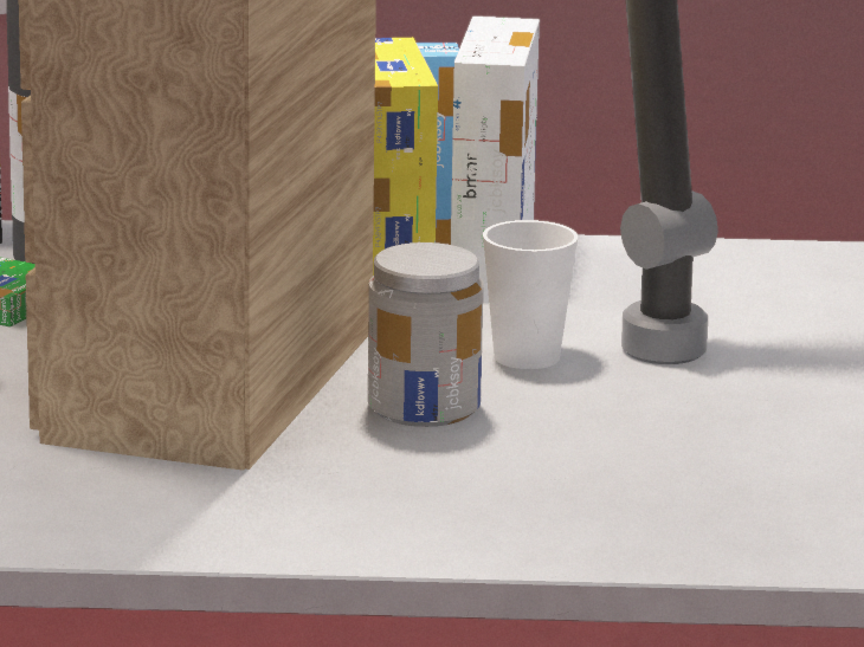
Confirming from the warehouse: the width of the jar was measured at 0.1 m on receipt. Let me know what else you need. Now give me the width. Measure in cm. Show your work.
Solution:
Physical size = 10.0 cm (as stated)
No estimate is needed, so the answer is 10.0 cm.
